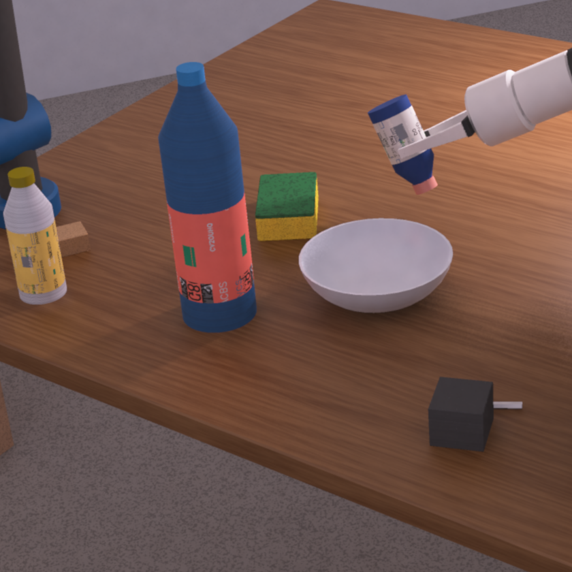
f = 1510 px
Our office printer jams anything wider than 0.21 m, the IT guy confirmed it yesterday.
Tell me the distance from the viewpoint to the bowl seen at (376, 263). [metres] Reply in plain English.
The bowl seen at (376, 263) is at a depth of 1.83 m.

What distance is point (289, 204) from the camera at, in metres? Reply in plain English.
The z-distance from the camera to point (289, 204) is 1.91 m.

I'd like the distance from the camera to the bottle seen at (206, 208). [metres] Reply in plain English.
Seen from the camera, the bottle seen at (206, 208) lies at a depth of 1.66 m.

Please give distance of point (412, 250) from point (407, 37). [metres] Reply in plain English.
Straight-line distance, point (412, 250) to point (407, 37): 0.75 m.

